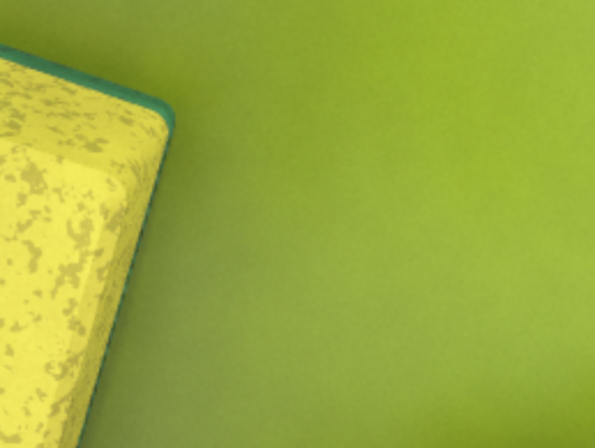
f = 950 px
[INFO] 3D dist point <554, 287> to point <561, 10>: 4.7 centimetres
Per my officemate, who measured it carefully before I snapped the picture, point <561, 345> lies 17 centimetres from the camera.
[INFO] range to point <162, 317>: 17.2 centimetres
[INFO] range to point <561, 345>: 17 centimetres
